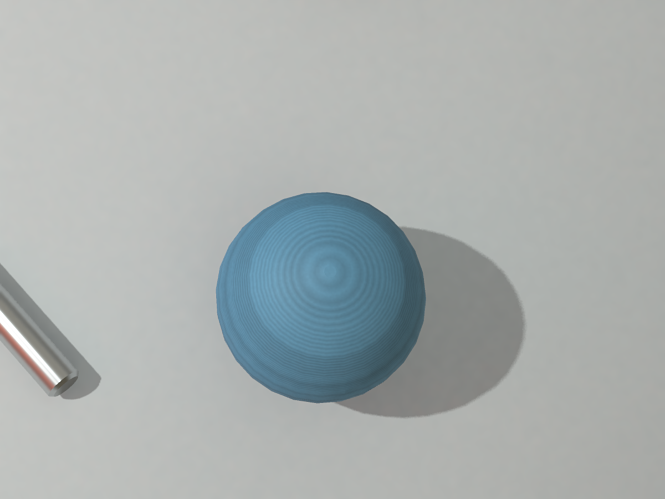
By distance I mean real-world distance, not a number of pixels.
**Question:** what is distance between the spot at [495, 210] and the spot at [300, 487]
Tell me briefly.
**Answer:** About 105mm.

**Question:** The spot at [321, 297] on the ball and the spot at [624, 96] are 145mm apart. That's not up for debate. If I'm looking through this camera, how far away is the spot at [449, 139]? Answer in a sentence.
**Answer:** It's 282mm away.

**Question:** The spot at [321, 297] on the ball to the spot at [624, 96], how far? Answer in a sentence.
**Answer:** You said it's 145mm.

